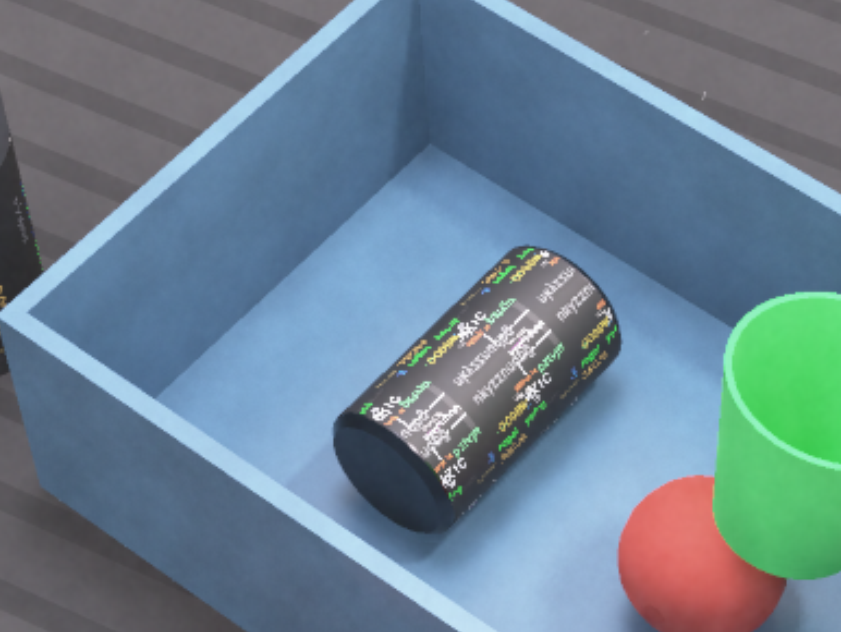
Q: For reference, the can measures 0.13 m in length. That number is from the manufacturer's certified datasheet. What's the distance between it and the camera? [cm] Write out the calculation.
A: Real size = 13.0 cm, as given
Edge pixels: (367, 500), (588, 278)
Size in the image = √((588 - 367)² + (500 - 278)²) = 313 px
Focal length ≈ 3100 px
Depth = focal length · real size / size in the image = 3100 · 13.0 / 313 = 128.8 cm
